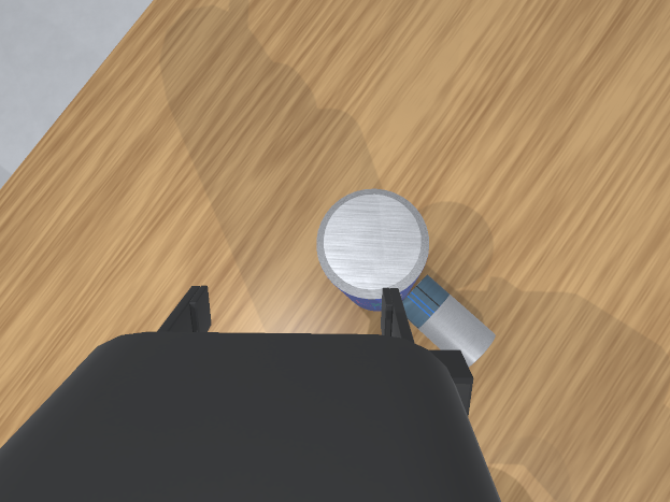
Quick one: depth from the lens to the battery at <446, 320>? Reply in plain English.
Close to 29 centimeters.
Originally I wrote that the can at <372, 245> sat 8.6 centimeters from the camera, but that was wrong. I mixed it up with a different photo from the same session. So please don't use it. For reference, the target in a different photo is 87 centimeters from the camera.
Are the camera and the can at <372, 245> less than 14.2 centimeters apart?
Nope
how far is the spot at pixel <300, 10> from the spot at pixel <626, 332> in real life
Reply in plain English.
approx 36.3 centimeters
